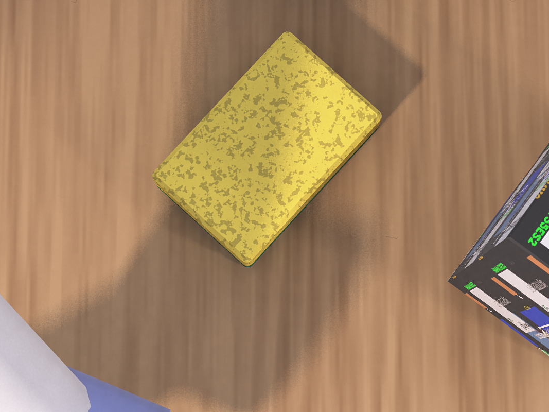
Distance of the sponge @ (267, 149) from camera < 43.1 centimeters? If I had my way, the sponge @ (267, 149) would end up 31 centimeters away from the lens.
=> No
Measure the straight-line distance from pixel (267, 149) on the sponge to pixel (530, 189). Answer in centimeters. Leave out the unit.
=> 13.3
